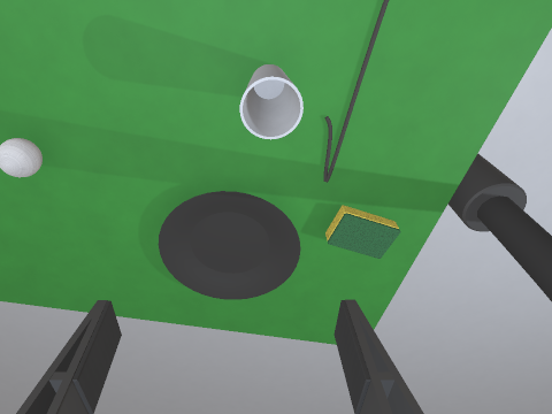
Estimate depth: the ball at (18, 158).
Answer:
17.3 inches
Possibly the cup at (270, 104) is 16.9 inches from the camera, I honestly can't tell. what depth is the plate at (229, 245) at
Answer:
23.6 inches
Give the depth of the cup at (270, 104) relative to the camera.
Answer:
17.6 inches
